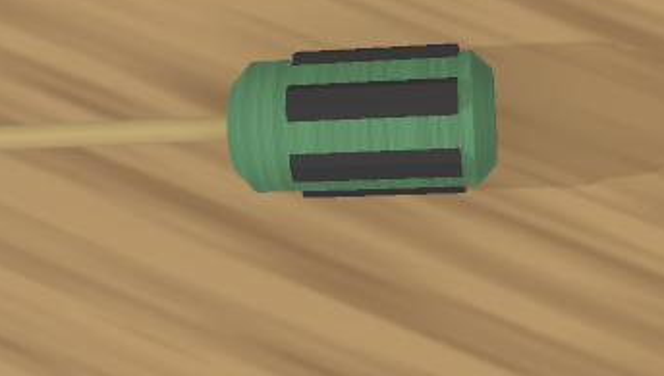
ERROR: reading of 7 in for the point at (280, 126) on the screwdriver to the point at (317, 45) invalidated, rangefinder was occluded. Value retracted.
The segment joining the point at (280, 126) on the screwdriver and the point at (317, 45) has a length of 1 in.
